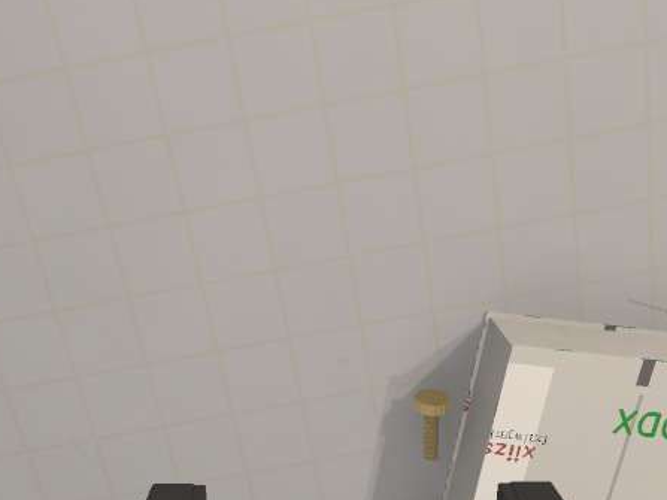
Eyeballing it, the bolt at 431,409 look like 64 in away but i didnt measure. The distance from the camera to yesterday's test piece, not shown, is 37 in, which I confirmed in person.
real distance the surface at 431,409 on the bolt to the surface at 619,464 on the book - 3 in
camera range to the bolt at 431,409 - 11 in
